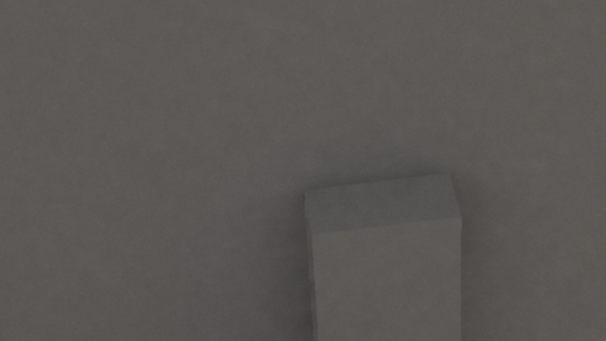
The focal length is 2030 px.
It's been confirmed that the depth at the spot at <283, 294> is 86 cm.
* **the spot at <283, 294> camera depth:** 86 cm
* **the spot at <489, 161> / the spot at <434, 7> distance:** 8 cm
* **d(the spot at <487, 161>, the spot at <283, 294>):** 11 cm
